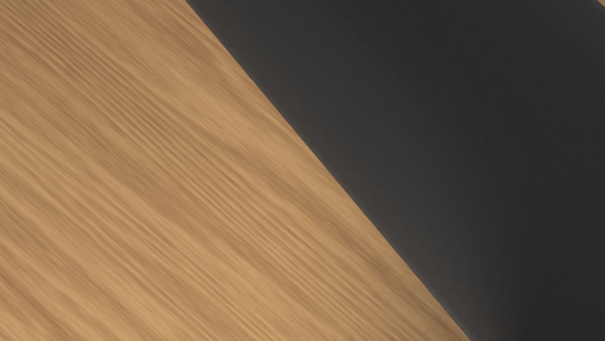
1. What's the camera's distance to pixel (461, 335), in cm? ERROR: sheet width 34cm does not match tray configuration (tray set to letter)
80.1
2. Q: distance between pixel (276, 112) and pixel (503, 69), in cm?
58.1
